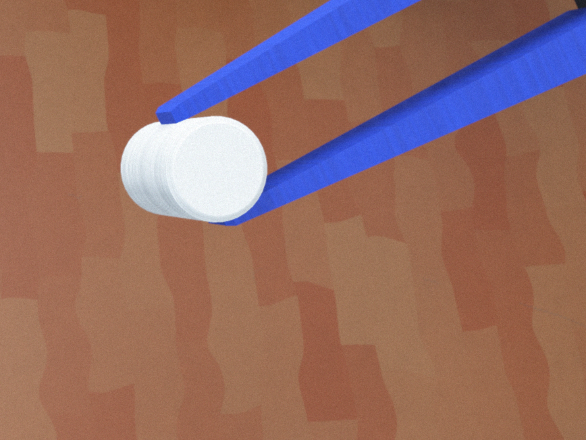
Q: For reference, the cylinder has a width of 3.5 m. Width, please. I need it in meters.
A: Roughly 0.019 m. The 3.5 m figure must have the wrong number or unit.
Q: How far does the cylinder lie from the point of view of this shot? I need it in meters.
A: Estimated at 0.27 m.
